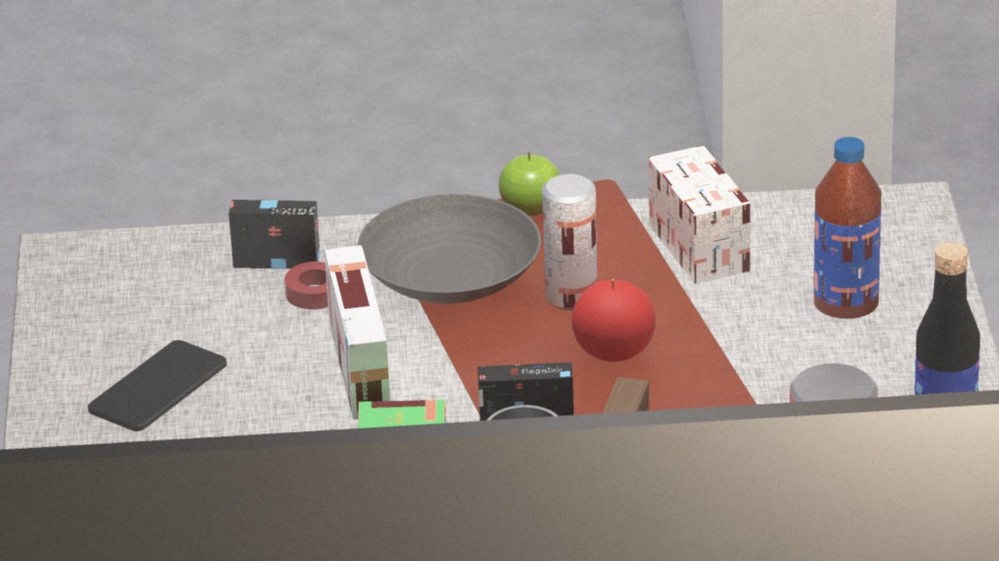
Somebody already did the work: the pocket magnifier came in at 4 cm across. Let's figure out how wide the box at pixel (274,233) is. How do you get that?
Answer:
Distance from the camera ≈ 407.8 cm
Endpoints: (230, 234), (318, 234)
Apparent size = 318 - 230 = 88 px
Focal length ≈ 3980 px
Physical size = distance from the camera * apparent size / focal length = 407.8 * 88 / 3980 = 9.0 cm
